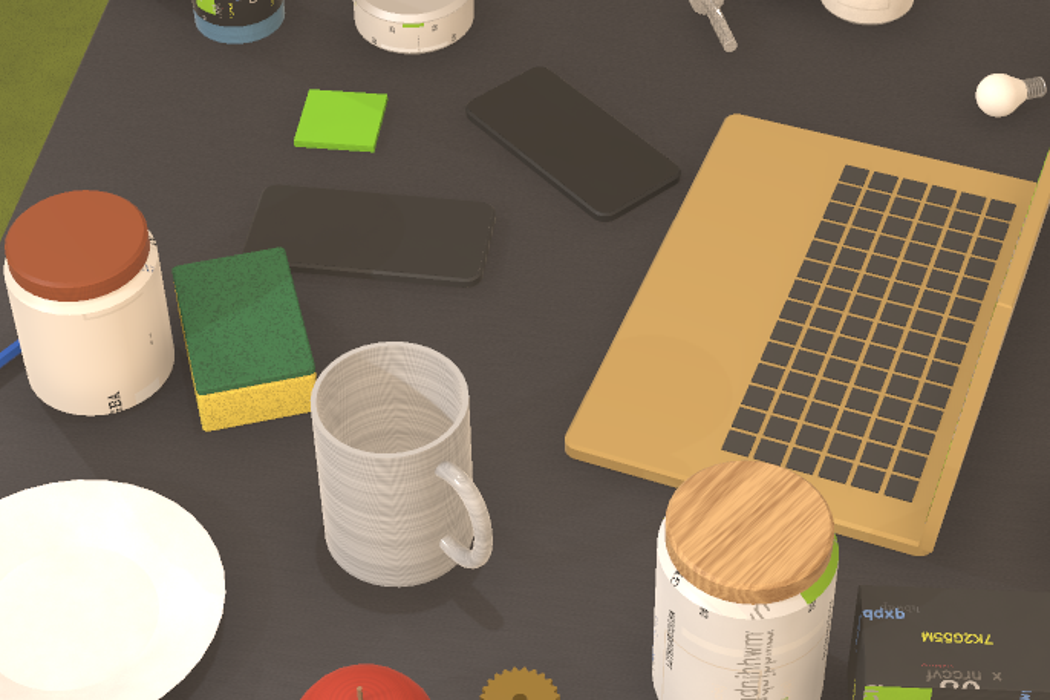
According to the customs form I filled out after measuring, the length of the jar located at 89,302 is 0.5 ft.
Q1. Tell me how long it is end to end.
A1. 0.5 ft.

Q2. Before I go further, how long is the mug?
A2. 0.5 ft.

